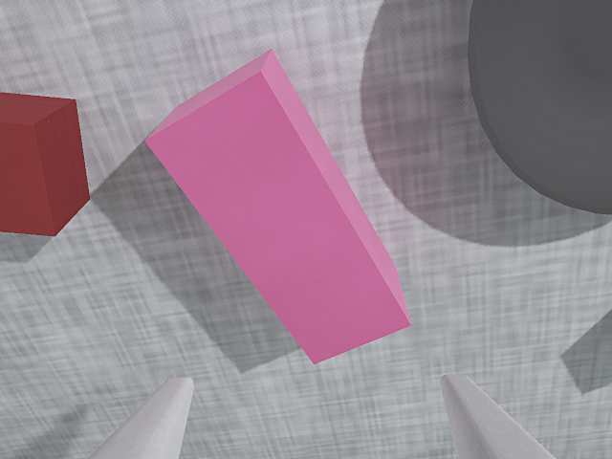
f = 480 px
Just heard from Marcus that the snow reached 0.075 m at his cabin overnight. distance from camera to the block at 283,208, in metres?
0.198 m
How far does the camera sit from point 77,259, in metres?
0.271 m
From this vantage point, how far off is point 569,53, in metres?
0.208 m
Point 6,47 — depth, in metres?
0.215 m
